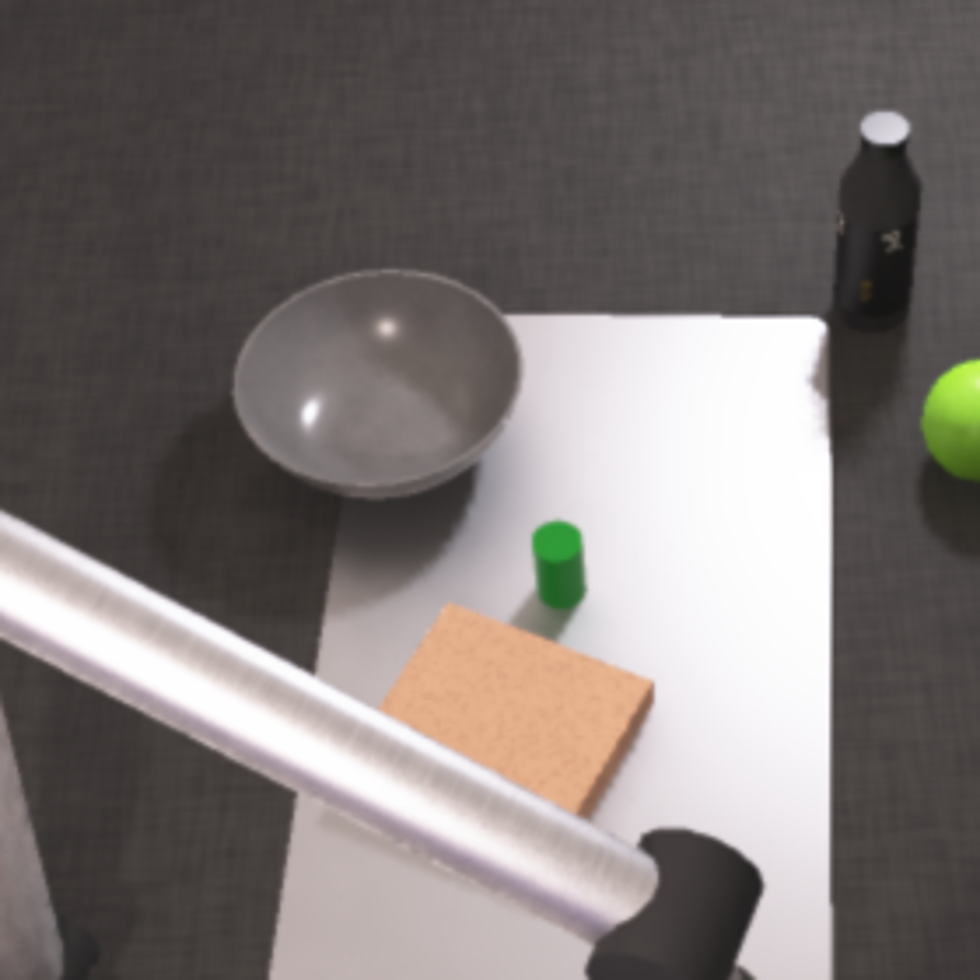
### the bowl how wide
0.18 metres

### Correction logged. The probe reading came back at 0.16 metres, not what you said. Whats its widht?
0.16 metres

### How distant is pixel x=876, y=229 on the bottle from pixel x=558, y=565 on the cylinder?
0.27 metres

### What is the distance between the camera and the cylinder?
1.23 metres

